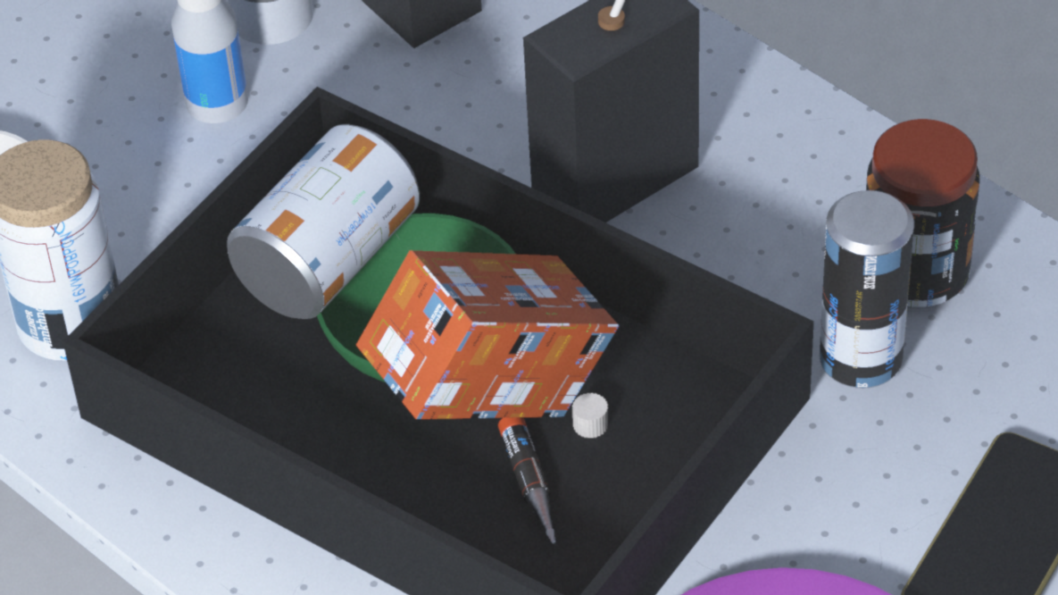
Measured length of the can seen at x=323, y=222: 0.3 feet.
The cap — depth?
approx. 4.5 feet
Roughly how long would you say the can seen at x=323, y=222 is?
0.3 feet
